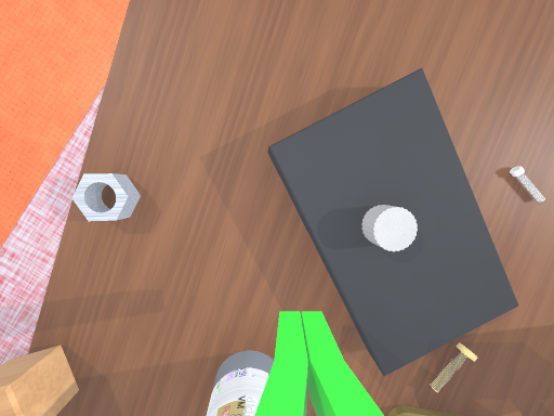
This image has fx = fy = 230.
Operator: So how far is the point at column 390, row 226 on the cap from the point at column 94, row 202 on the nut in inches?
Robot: About 6.4 inches
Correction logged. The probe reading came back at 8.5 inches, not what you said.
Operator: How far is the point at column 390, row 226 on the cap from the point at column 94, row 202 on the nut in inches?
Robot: 8.5 inches
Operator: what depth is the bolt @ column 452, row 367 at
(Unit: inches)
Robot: About 8.3 inches
